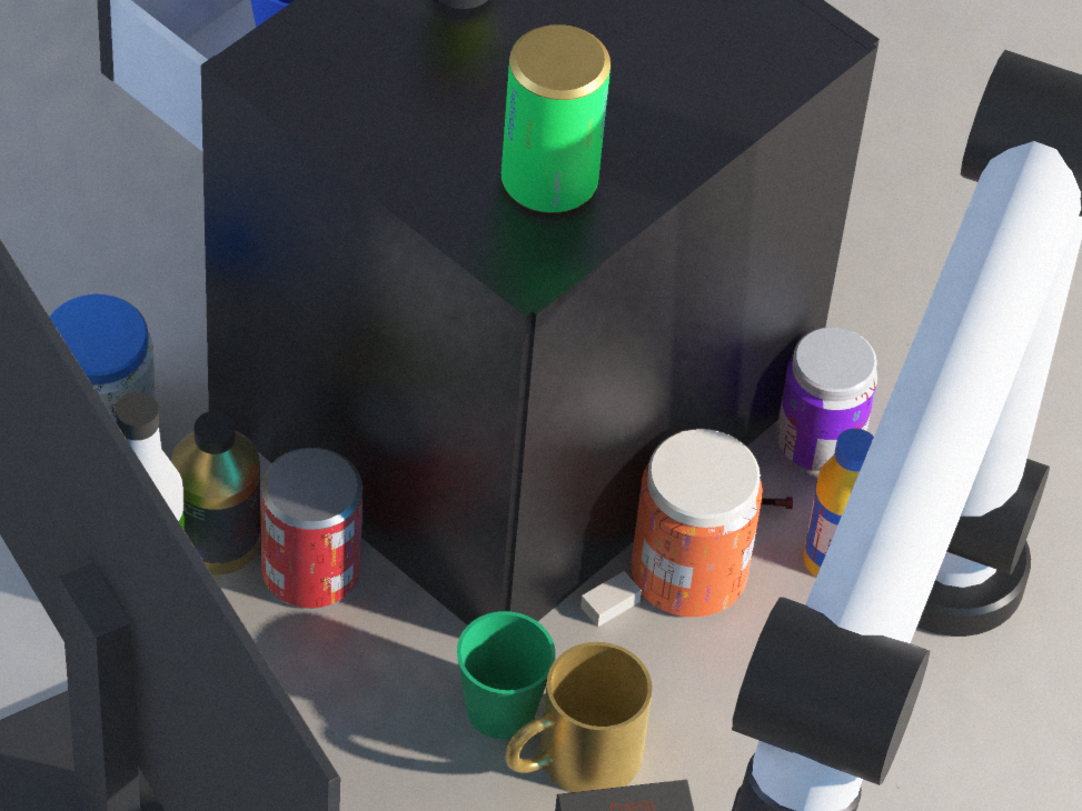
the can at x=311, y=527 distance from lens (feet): 9
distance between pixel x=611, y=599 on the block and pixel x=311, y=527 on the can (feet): 0.8
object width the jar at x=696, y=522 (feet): 0.3
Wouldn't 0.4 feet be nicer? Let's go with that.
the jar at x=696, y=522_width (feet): 0.3
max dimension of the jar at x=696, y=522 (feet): 0.5
